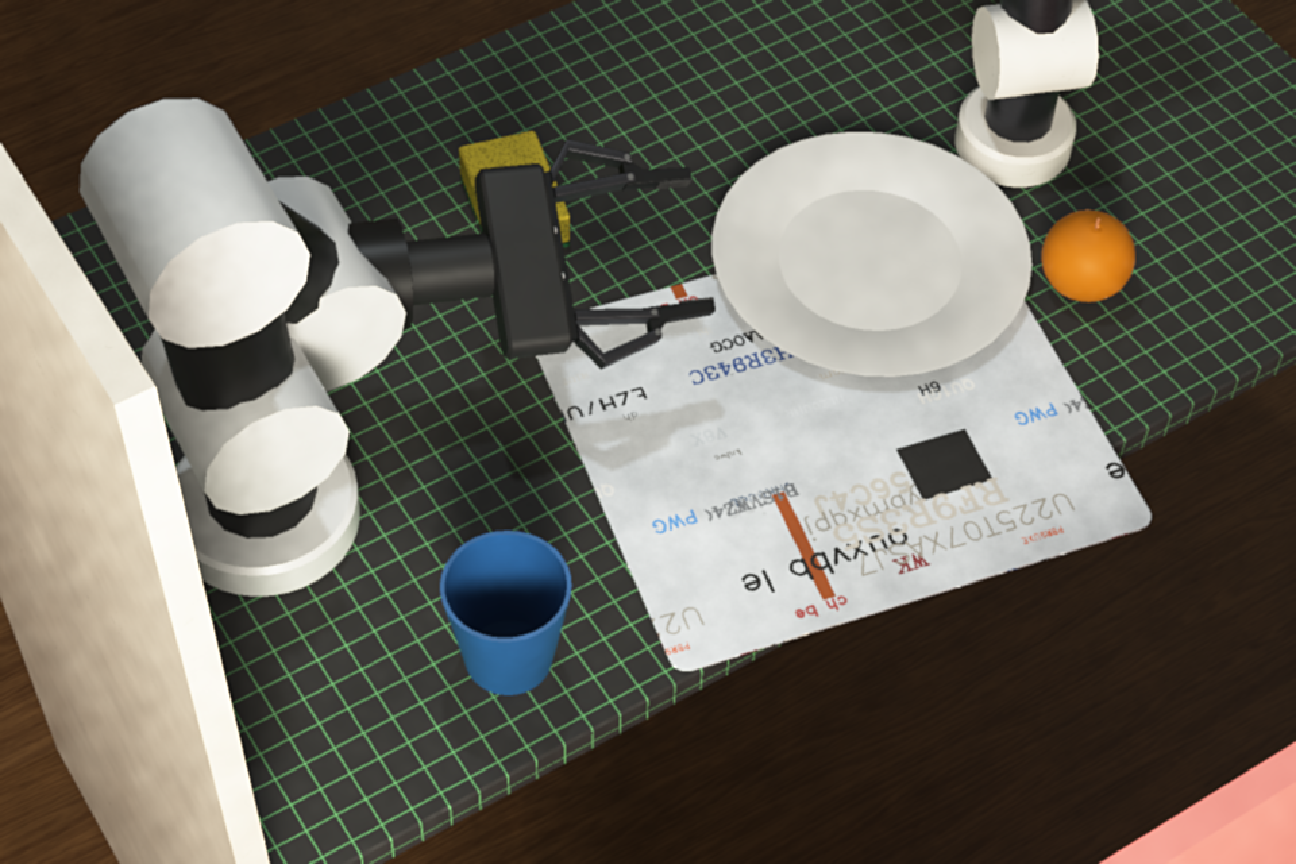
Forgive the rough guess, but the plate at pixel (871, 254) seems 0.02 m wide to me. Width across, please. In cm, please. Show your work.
Depth: about 184.1 cm
Edge pixels: (713, 254), (1030, 254)
Size in the image = 1030 - 713 = 317 px
Focal length: about 2330 px
Real size = depth * size in the image / focal length = 184.1 * 317 / 2330 = 25.0 cm
